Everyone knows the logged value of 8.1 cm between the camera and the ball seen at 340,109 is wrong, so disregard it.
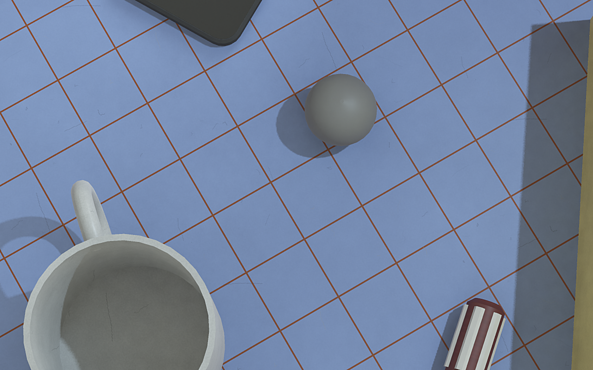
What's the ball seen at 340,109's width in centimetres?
~3.7 cm.
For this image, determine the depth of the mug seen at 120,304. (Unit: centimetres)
~79.3 cm.
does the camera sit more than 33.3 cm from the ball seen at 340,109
Yep.
